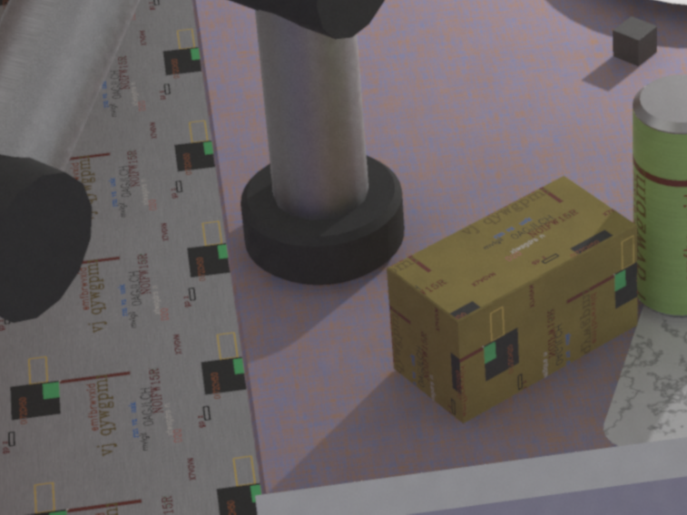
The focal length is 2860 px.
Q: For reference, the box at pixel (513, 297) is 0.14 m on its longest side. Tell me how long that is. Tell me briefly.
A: 0.14 m, going by the figure you gave.
